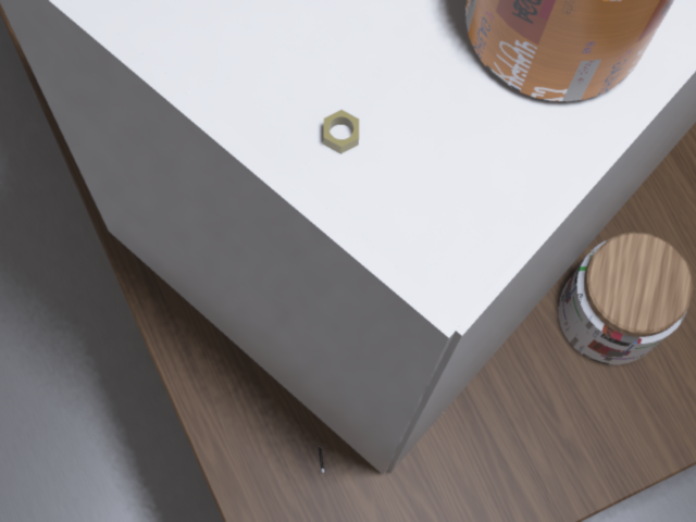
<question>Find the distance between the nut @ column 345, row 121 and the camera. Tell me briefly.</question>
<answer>Roughly 526 millimeters.</answer>
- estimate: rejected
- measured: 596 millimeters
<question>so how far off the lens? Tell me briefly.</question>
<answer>The stated value is 596 millimeters.</answer>
